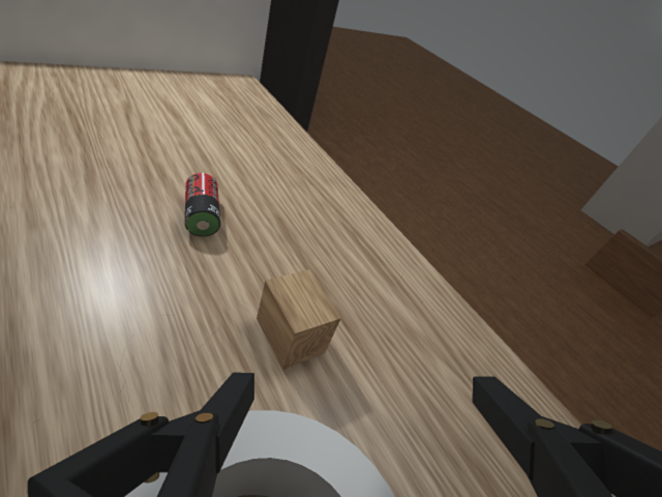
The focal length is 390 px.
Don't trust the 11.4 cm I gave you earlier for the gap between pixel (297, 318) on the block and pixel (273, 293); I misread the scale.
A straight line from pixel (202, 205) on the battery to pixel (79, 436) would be 16.2 cm long.
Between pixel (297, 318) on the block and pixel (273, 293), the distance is 2.2 cm.
